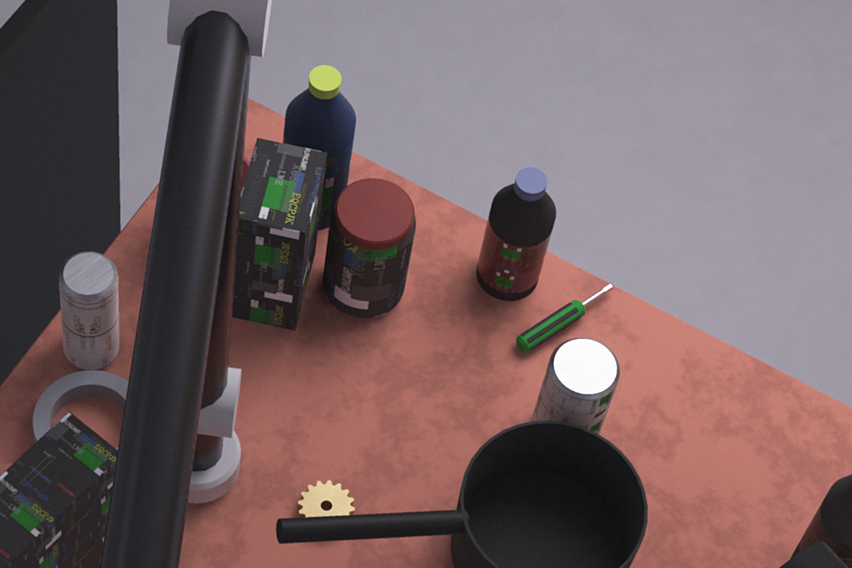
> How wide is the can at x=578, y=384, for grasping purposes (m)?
Around 0.06 m
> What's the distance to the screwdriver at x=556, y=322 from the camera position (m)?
Around 2.18 m
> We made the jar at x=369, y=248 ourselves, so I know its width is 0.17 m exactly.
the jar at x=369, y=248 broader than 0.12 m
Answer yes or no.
Yes
